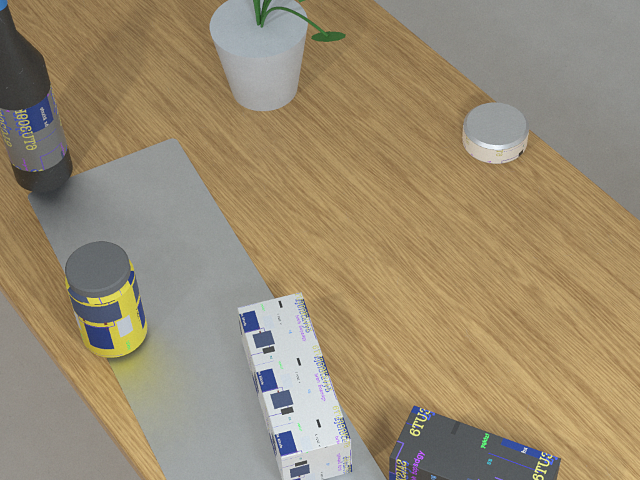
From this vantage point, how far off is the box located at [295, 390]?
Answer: The scene depth at the box located at [295, 390] is 4.6 ft.
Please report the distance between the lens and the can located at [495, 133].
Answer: The distance between the lens and the can located at [495, 133] is 5.5 ft.
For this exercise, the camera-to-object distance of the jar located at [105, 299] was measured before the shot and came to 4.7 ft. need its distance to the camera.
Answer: In camera coordinates, the jar located at [105, 299] has a depth of 4.7 ft.
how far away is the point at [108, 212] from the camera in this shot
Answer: Measured from the camera, the point at [108, 212] is 5.5 ft away.
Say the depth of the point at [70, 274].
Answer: The depth of the point at [70, 274] is 4.7 ft.
